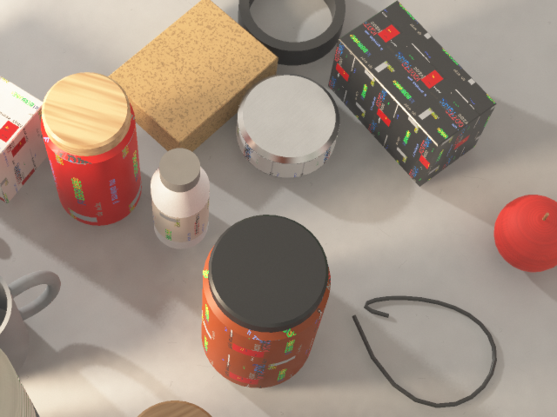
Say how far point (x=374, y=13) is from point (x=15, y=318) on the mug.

approx. 43.1 cm

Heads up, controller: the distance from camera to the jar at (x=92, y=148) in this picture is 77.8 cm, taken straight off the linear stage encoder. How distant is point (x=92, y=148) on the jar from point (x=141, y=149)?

approx. 15.5 cm

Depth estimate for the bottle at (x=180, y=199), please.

approx. 82.2 cm

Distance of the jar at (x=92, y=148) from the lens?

77.8 cm

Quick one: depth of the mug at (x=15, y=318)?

approx. 79.1 cm

